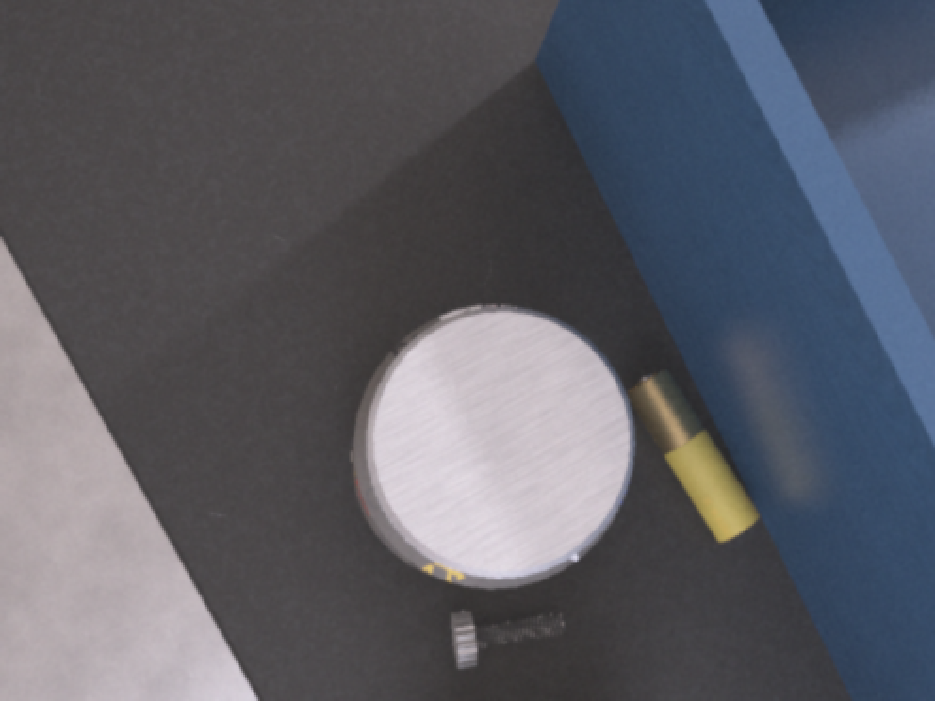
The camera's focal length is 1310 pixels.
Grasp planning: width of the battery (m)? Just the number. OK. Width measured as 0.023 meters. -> 0.023
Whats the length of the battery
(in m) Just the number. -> 0.091
